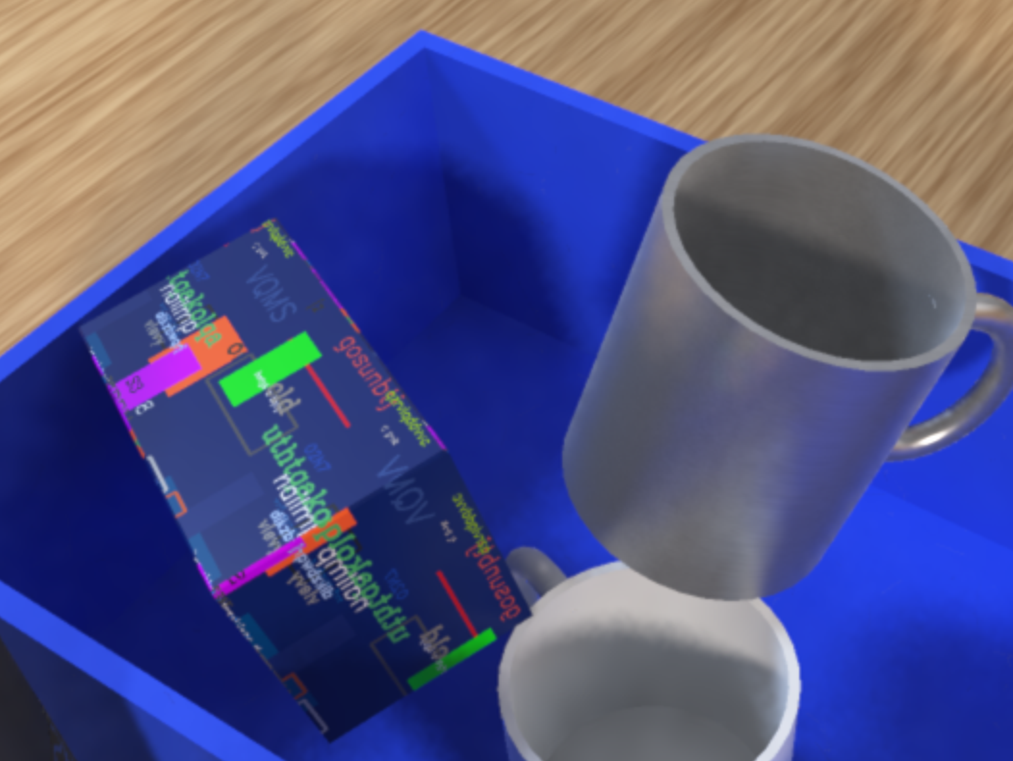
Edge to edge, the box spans 7 cm.
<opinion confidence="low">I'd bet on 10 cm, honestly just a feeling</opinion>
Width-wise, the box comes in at 7 cm.
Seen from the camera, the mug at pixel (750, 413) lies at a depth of 37 cm.
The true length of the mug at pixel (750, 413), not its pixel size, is 13 cm.
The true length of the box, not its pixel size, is 14 cm.
